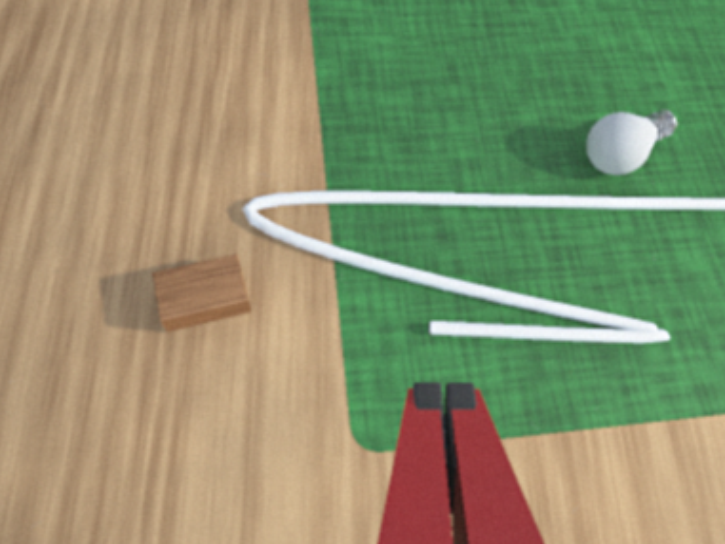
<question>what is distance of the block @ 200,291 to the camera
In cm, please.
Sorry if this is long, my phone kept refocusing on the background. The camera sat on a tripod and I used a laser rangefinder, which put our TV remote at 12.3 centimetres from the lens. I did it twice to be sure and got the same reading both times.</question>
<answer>Depth: 26.3 centimetres.</answer>
